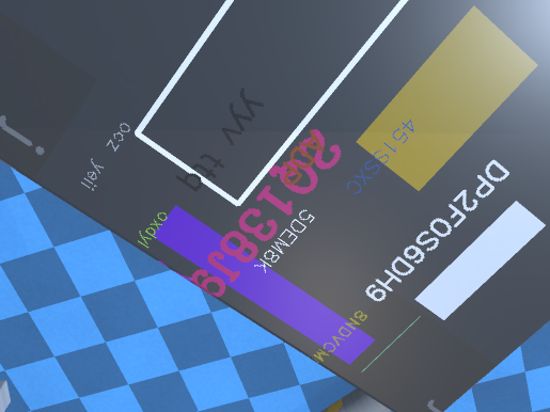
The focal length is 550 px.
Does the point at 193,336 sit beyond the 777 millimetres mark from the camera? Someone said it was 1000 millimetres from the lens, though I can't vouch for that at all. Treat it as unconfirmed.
nope
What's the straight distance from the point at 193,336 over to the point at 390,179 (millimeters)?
70 millimetres
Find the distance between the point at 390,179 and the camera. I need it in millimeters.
62 millimetres
